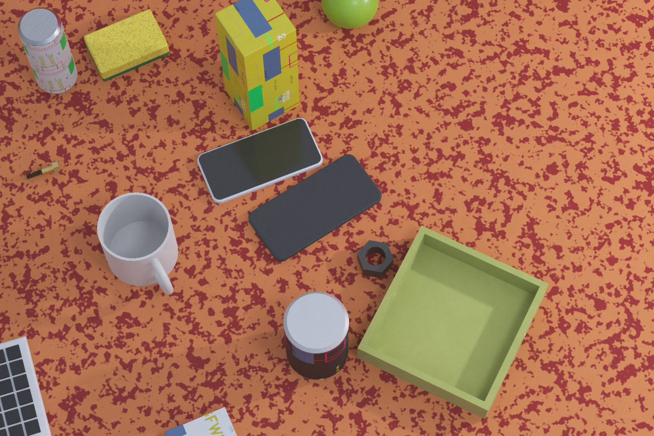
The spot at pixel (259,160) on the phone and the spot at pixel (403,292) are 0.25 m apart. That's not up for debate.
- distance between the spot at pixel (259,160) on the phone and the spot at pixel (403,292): 0.25 m
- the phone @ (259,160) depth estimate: 1.96 m
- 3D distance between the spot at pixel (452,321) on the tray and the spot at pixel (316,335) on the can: 0.2 m
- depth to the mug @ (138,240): 1.92 m
